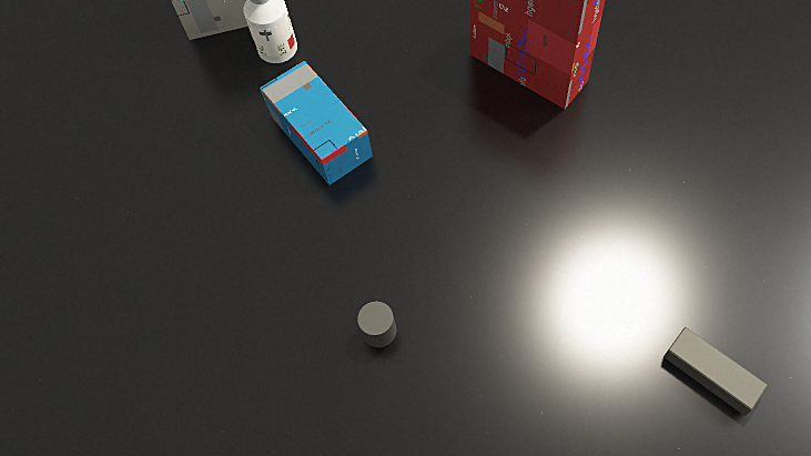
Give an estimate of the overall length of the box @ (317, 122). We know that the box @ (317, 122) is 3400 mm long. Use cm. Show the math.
3400 mm can't be right, so I'll go by the picture.
Distance from the camera ≈ 103.8 cm
Endpoints: (280, 77), (355, 166)
Apparent size = sqrt((355 - 280)^2 + (166 - 77)^2) = 116 px
Focal length ≈ 810 px
Real size = distance from the camera * apparent size / focal length = 103.8 * 116 / 810 = 14.9 cm
